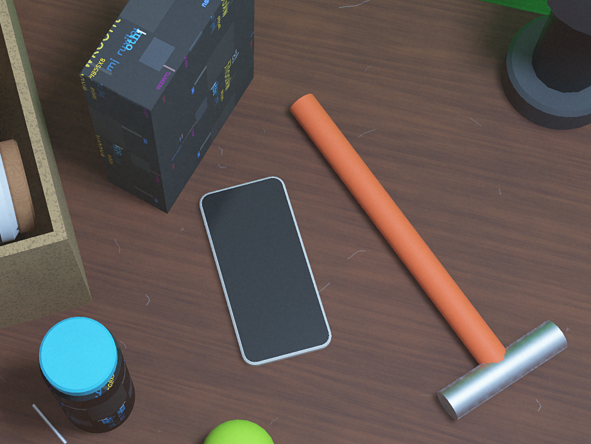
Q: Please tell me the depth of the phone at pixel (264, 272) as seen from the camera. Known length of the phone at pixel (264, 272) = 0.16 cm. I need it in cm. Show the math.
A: 0.16 cm can't be right, so I'll go by the picture.
True size ≈ 15.8 cm
Endpoints: (241, 184), (289, 356)
Size in pixels = √((289 - 241)² + (356 - 184)²) = 179 px
Focal length ≈ 1310 px
Depth = focal length · true size / size in pixels = 1310 · 15.8 / 179 = 115.6 cm
